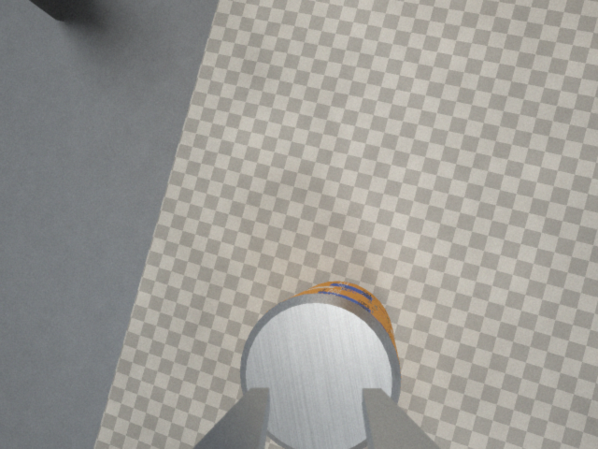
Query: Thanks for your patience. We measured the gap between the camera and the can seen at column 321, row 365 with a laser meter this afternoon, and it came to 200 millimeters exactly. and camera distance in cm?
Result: 20 cm
